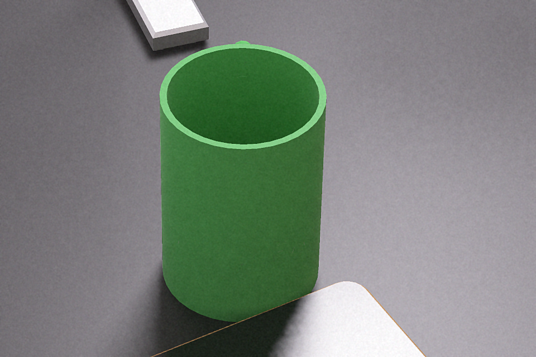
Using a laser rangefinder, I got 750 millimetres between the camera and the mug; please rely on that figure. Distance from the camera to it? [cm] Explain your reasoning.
Distance from the camera = 75.0 cm (given)
Answer: 75.0 cm
